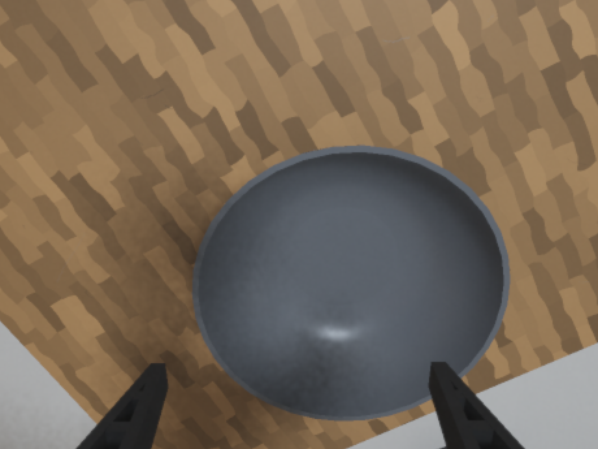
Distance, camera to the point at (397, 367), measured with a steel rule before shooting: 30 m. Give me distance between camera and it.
30 m can't be right. It looks like about 30.5 centimeters.

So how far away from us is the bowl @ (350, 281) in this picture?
30.9 centimeters

